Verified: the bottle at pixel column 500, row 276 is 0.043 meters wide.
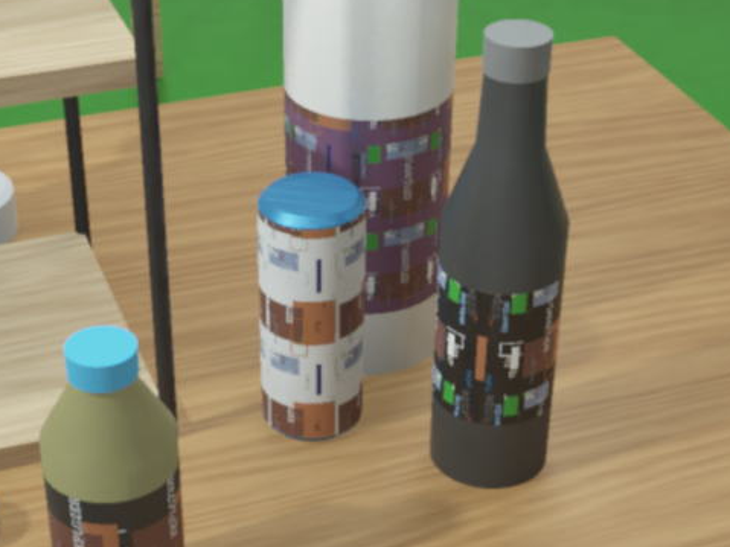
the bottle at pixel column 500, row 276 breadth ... 0.043 meters.
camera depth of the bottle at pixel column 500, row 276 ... 0.551 meters.
